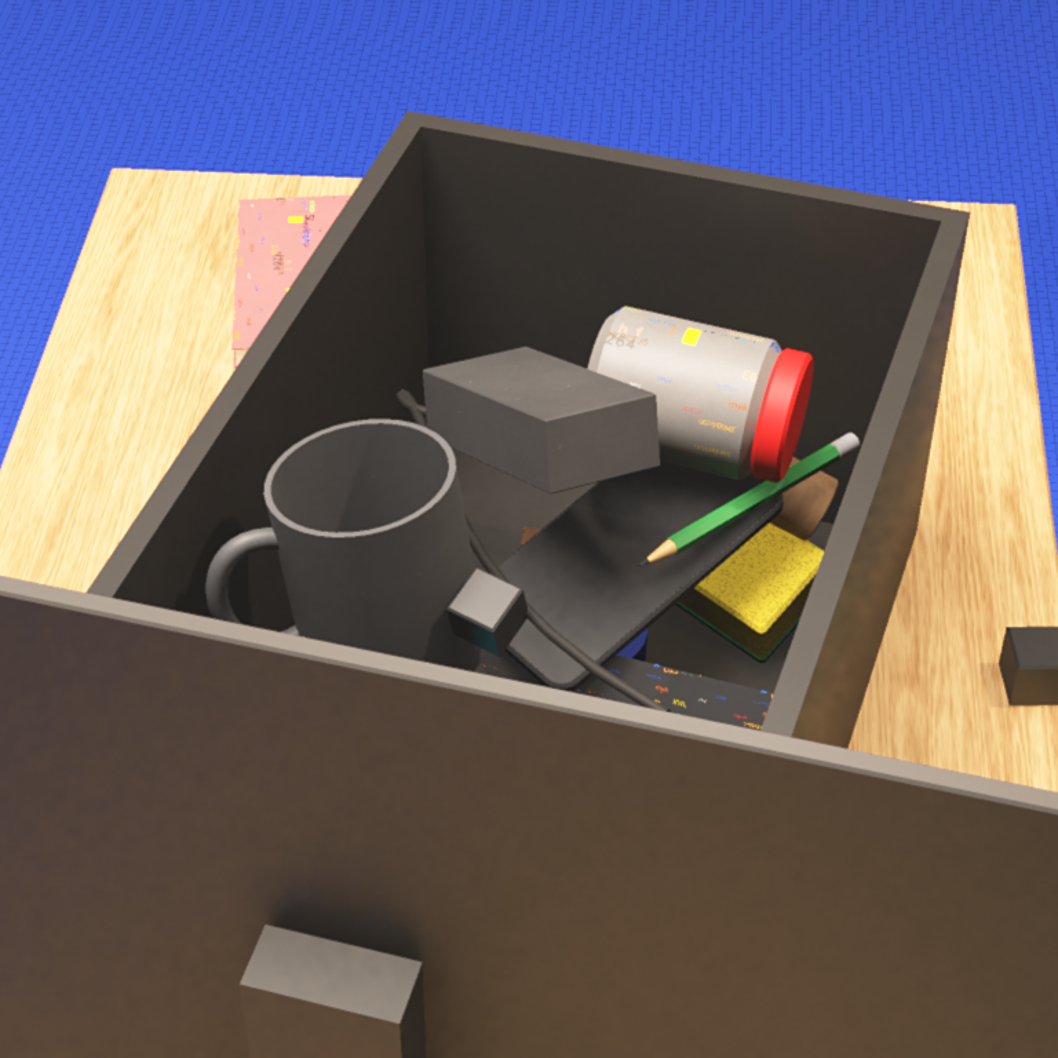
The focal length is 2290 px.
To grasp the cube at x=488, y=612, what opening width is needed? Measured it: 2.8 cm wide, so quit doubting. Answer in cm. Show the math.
True size = 2.8 cm (as stated)
So the width is 2.8 cm.
